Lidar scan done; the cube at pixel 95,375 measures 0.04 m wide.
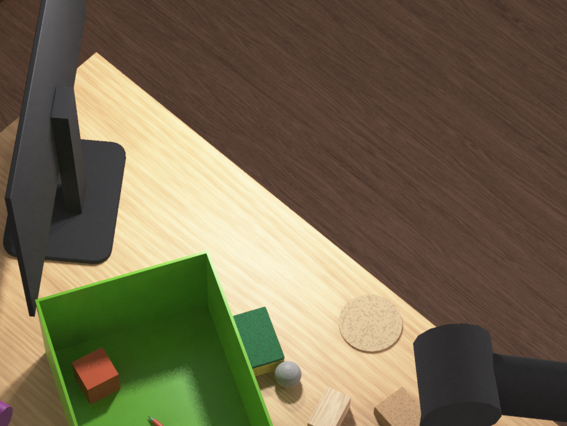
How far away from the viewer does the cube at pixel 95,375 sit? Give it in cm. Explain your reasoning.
Actual span ≈ 4.0 cm (given)
Edge pixels: (78, 384), (114, 366)
Apparent span = √((114 − 78)² + (384 − 366)²) = 40 px
Focal length ≈ 1910 px
Depth = focal length × actual span / apparent span = 1910 × 4.0 / 40 = 191.0 cm
